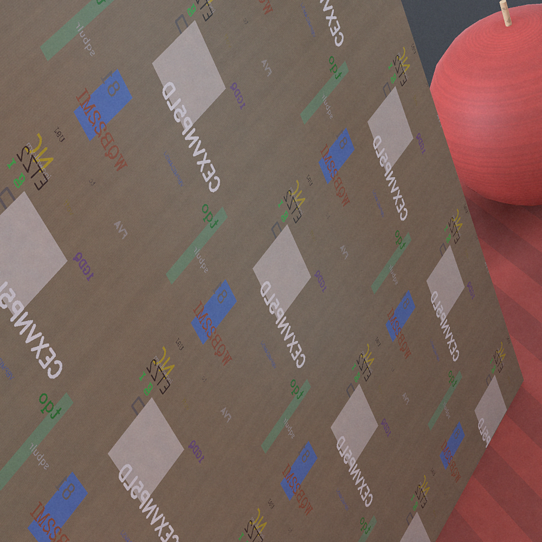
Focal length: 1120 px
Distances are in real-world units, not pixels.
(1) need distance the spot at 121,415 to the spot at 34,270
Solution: roughly 4.1cm
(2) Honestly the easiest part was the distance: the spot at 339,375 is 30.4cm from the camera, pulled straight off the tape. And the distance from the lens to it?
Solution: 30.4cm
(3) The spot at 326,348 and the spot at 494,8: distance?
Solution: roughly 211.2cm
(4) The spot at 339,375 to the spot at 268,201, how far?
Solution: roughly 5.9cm
